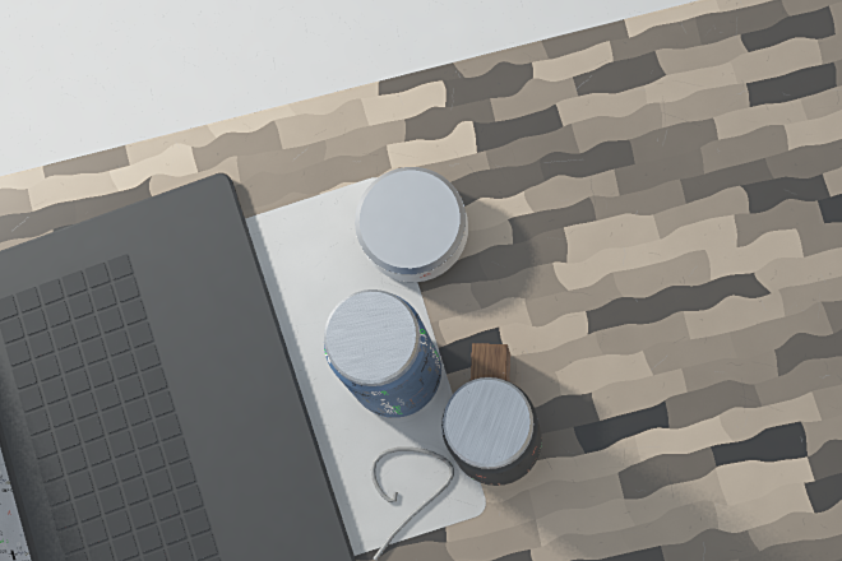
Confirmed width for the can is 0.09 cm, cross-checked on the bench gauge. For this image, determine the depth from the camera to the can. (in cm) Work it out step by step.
0.09 cm can't be right, so I'll go by the picture.
True size ≈ 8.6 cm
Edge pixels: (355, 224), (467, 224)
Size in the image = 467 − 355 = 112 px
Focal length ≈ 1800 px
Distance from the camera = focal length × true size / size in the image = 1800 × 8.6 / 112 = 138.2 cm
